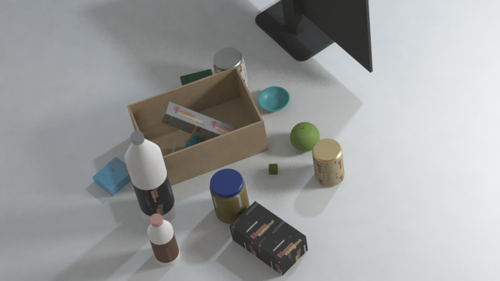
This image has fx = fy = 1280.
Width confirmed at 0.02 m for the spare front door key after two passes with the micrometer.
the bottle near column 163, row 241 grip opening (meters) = 0.06
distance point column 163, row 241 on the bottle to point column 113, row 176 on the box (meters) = 0.31
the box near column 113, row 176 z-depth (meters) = 3.24
